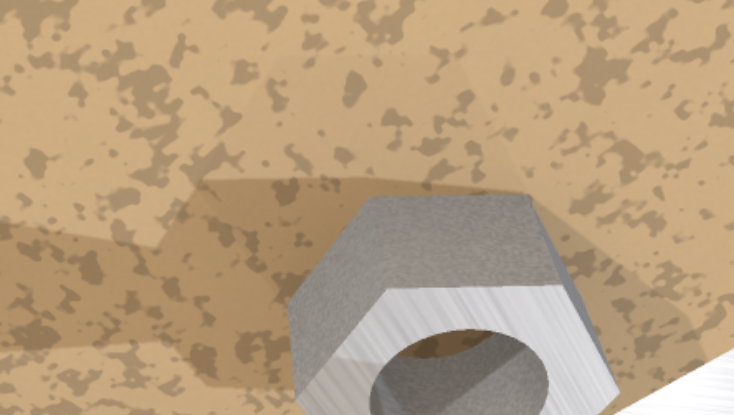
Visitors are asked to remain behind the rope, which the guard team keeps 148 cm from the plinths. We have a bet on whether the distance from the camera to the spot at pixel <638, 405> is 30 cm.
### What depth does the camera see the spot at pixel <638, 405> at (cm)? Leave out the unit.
22.2

